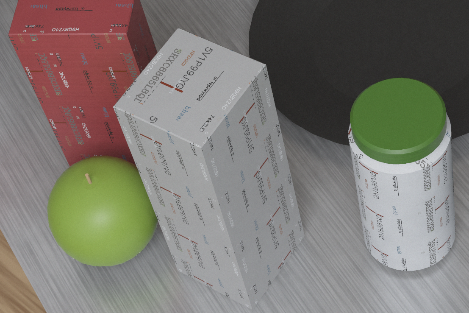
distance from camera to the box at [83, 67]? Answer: Approx. 35.6 inches.
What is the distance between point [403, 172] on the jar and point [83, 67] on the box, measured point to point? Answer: Approx. 9.4 inches.
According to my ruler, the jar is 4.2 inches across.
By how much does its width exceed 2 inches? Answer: 2.2 inches.
